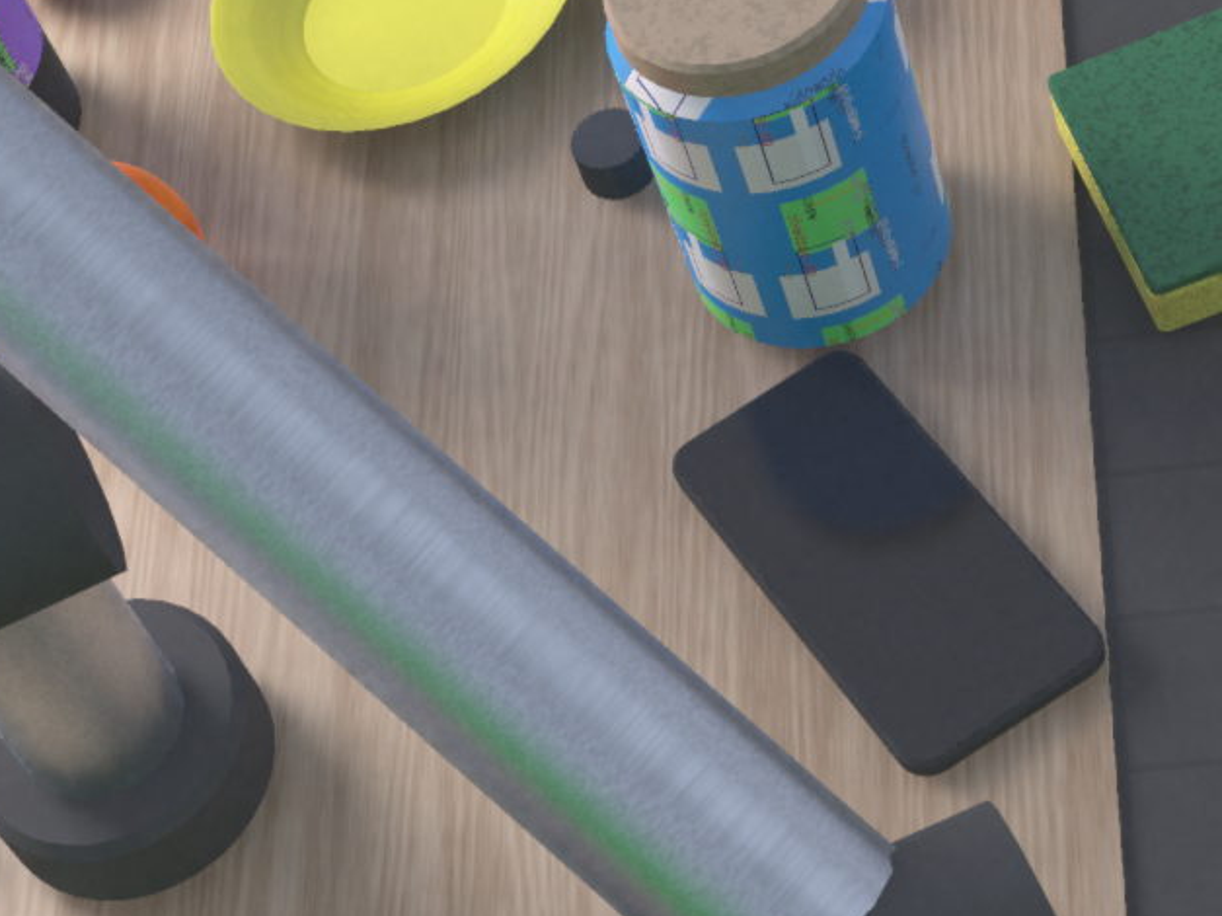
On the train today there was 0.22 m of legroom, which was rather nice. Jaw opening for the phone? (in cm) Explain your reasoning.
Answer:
Distance from the camera ≈ 103.7 cm
Edge pixels: (795, 633), (977, 489)
Apparent span = sqrt((977 - 795)^2 + (633 - 489)^2) = 232 px
Focal length ≈ 3360 px
Actual span = distance from the camera * apparent span / focal length = 103.7 * 232 / 3360 = 7.2 cm
